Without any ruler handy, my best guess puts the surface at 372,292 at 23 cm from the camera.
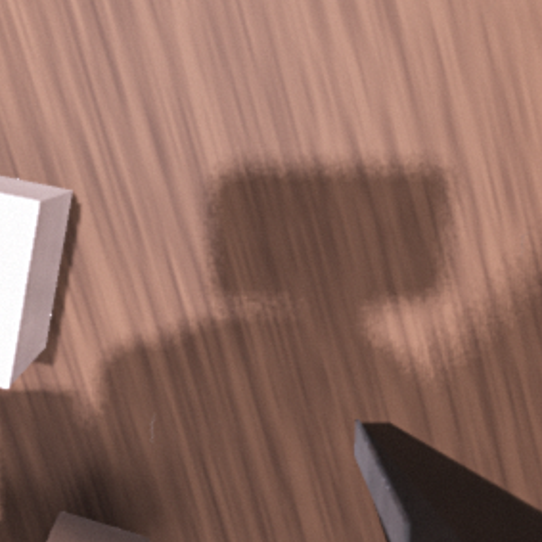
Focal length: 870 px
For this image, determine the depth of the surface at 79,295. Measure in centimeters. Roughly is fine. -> 17
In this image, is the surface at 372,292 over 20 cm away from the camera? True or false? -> False
